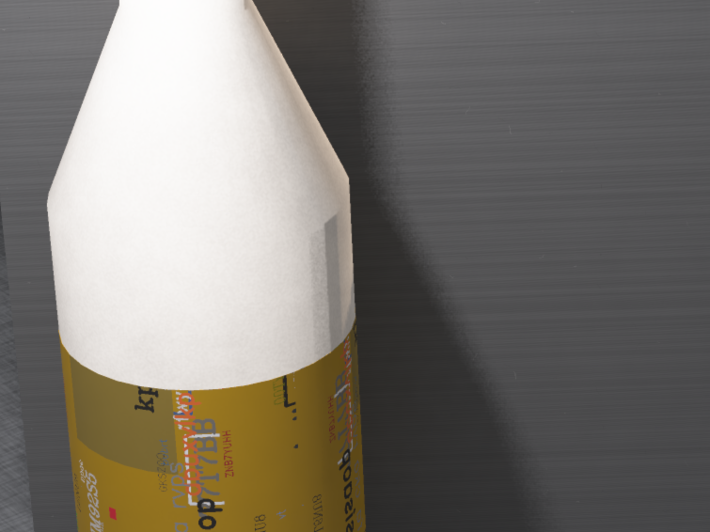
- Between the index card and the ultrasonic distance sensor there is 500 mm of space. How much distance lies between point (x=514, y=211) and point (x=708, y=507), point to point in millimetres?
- Around 110 mm.
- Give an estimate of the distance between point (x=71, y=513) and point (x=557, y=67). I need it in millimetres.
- It comes to 195 mm.
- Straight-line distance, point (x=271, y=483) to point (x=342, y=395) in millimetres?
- Roughly 30 mm in a straight line.
